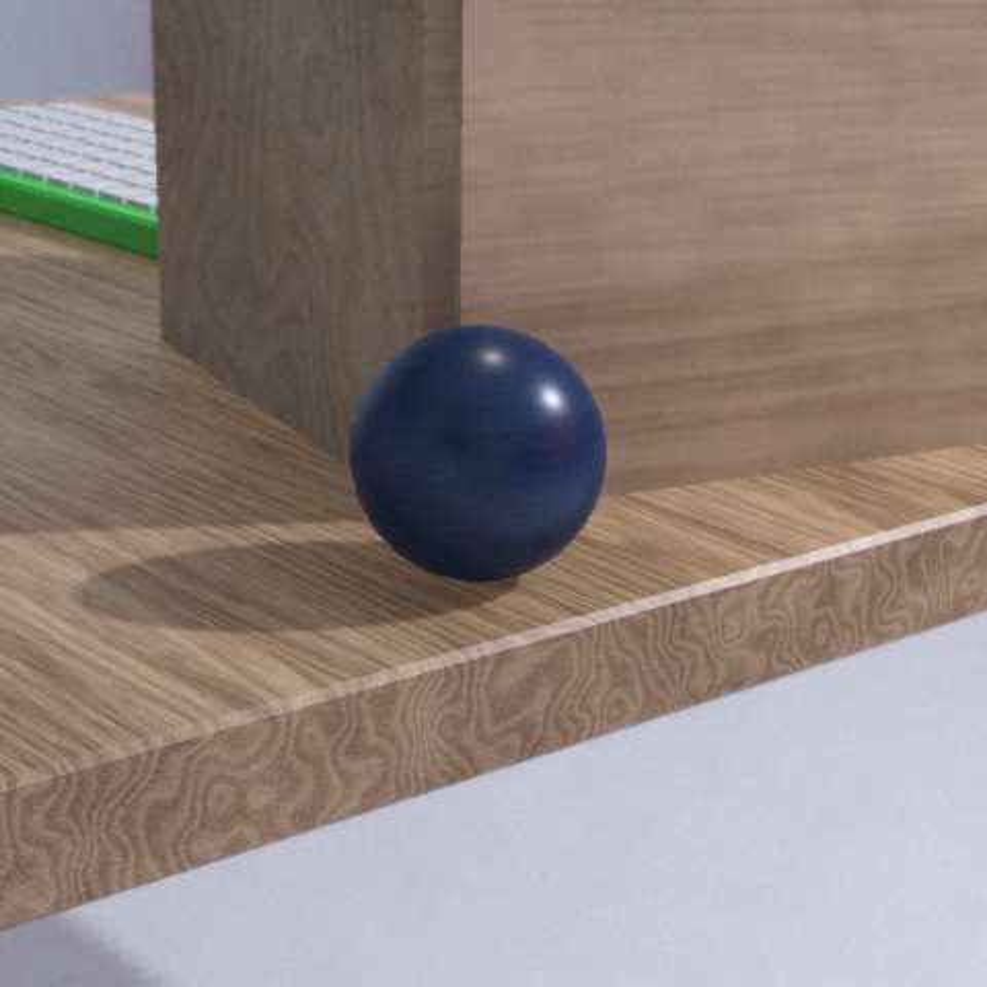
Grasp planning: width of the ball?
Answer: Roughly 55 mm
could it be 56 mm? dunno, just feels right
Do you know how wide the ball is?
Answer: Roughly 55 mm
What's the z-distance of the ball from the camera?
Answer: Roughly 477 mm
